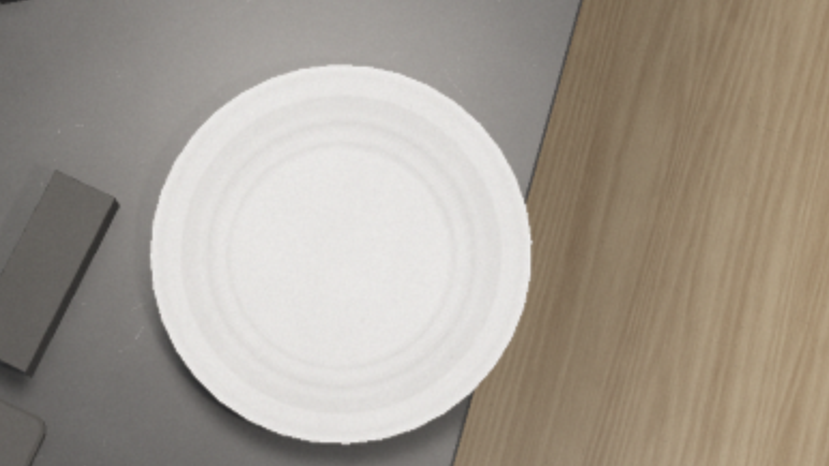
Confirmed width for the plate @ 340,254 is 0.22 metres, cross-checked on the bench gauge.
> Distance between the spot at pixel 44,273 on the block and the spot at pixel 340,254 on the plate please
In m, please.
0.173
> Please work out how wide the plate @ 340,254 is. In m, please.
0.22
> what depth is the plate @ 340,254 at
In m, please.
1.167
